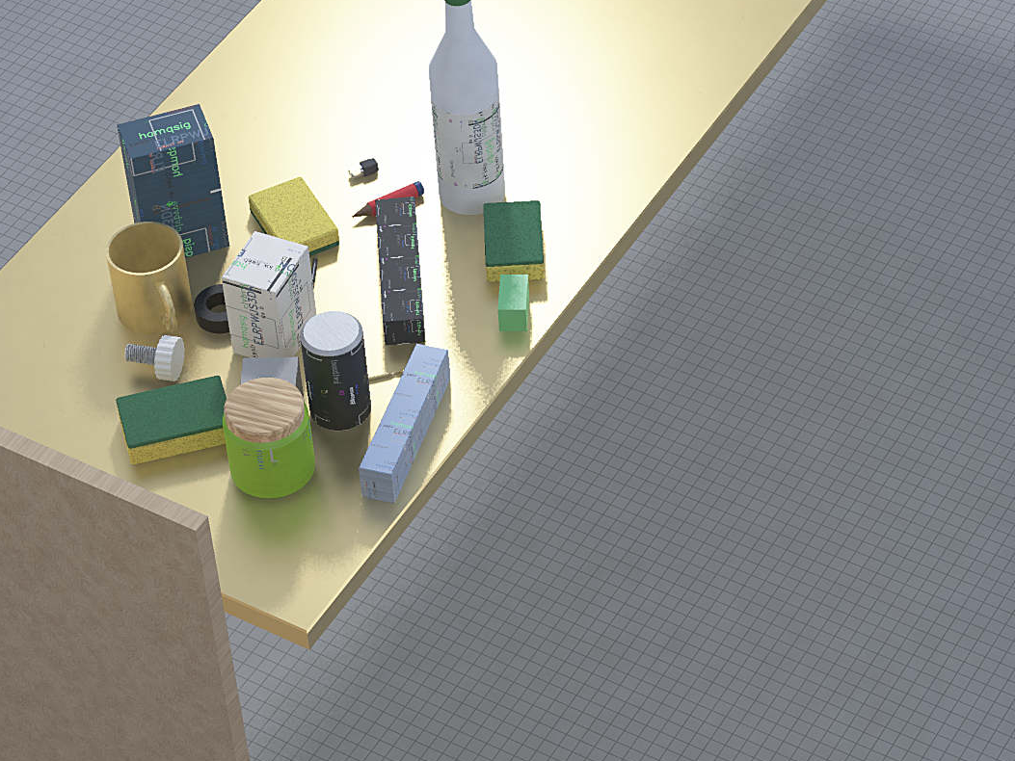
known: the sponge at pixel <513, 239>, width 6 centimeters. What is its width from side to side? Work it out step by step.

True size = 6.0 cm (as stated)
So the width is 6.0 cm.
